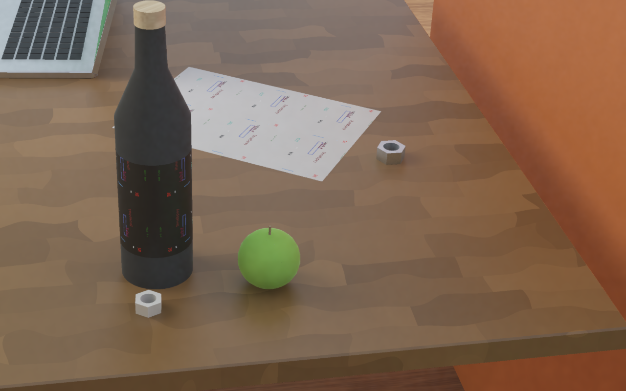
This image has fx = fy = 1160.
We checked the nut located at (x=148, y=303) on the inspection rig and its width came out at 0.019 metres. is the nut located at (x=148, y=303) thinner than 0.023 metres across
Yes
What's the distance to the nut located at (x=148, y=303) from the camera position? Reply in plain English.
The camera is 0.869 metres from the nut located at (x=148, y=303).
